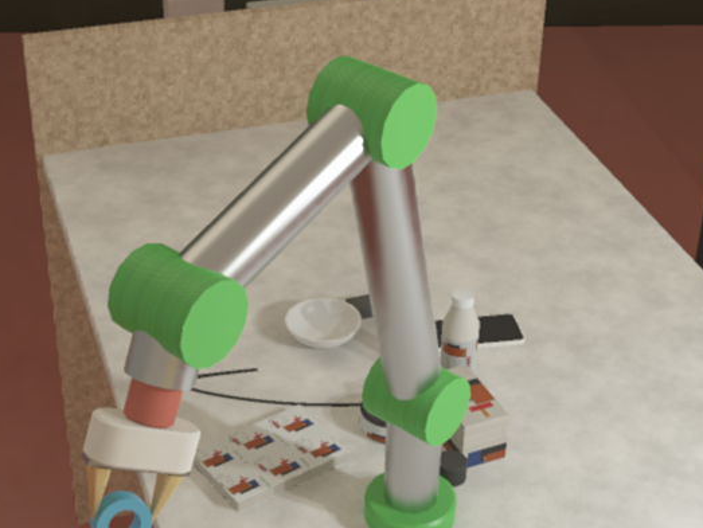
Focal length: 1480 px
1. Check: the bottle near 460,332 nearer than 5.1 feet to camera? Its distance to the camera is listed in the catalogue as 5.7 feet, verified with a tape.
No.
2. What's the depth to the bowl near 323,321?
Relative to the camera, the bowl near 323,321 sits at a depth of 6.2 feet.
